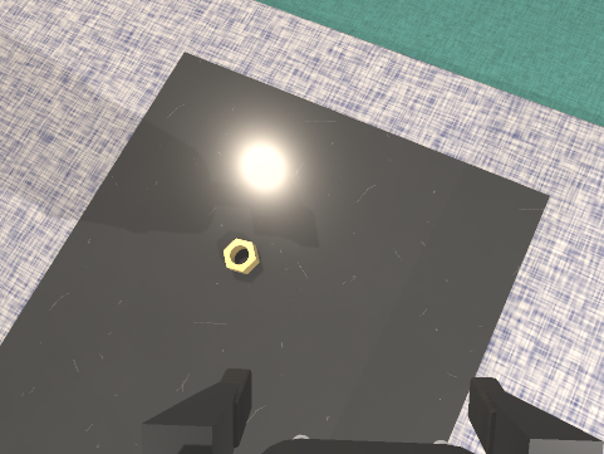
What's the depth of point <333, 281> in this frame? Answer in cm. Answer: 30 cm
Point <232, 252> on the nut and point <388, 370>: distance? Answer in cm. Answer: 12.1 cm
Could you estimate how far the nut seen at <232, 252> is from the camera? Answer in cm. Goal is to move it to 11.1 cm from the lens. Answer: 31 cm
